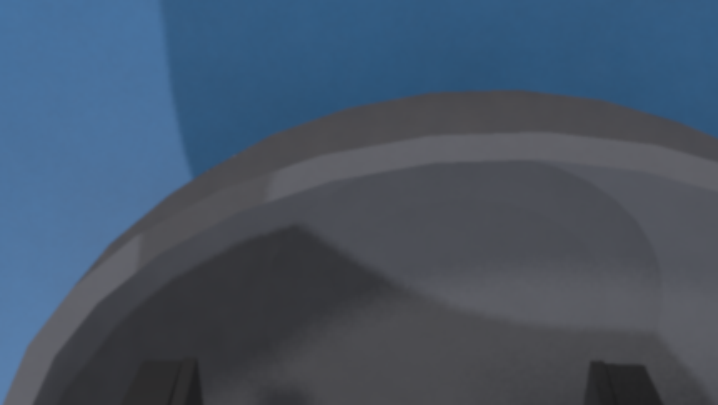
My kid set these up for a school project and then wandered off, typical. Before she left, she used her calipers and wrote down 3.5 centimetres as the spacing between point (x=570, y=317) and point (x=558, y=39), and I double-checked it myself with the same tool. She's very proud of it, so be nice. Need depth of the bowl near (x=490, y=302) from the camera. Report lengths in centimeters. 10.9 centimetres
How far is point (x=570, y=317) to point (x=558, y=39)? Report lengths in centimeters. 3.5 centimetres
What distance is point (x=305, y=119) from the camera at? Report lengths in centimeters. 9.8 centimetres
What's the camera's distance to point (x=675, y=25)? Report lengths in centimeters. 9 centimetres
